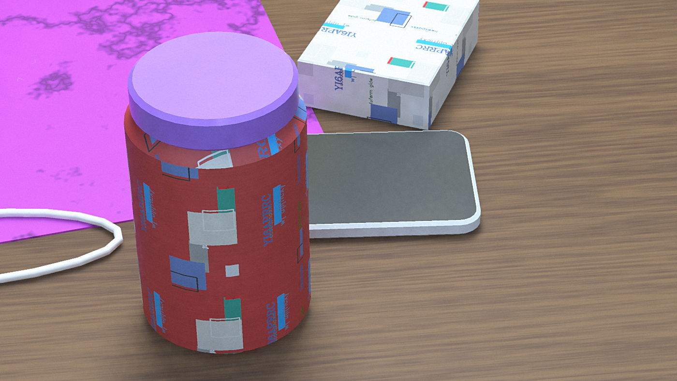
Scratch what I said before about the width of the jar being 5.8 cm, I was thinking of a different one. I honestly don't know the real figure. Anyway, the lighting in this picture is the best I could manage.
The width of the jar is 7.3 cm.
